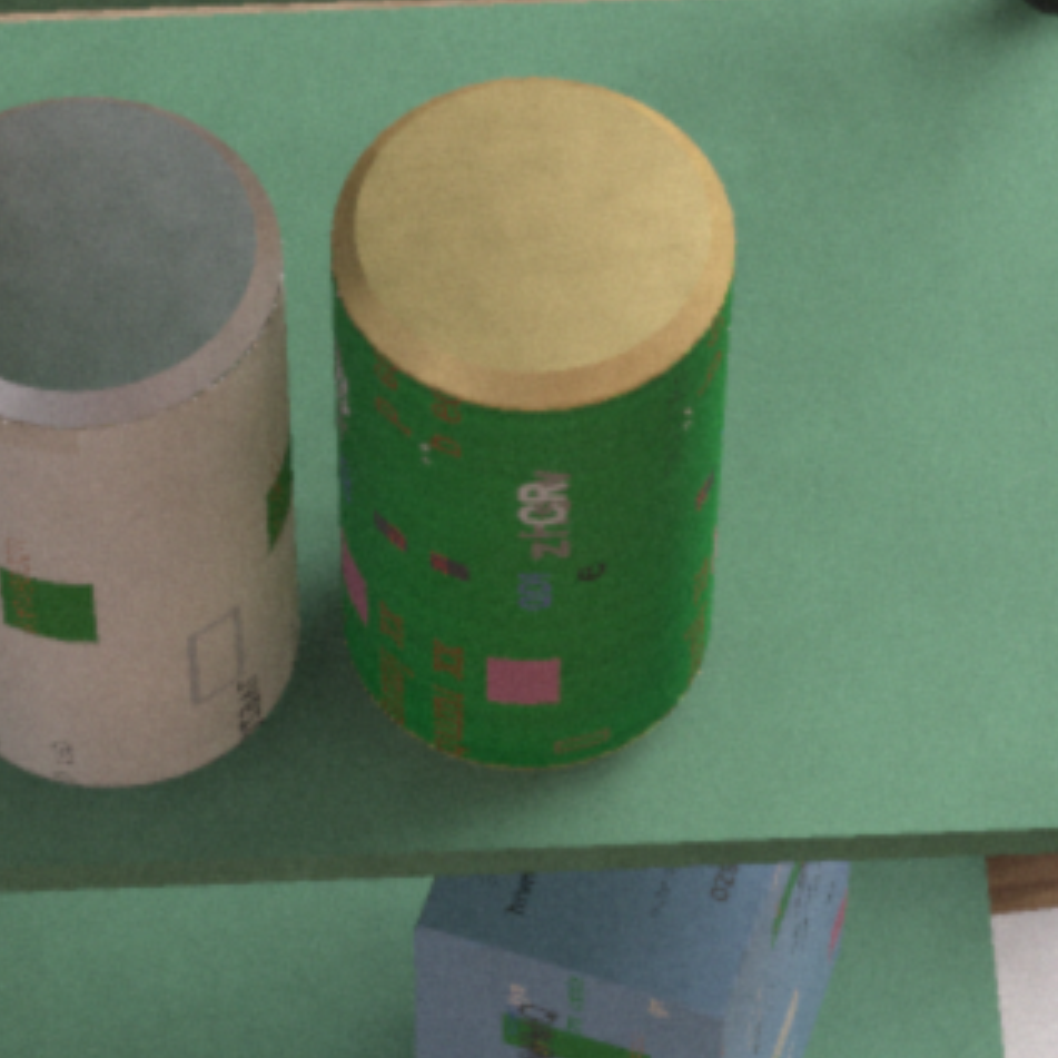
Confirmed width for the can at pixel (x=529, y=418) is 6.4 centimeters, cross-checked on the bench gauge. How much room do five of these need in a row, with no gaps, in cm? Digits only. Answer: 32
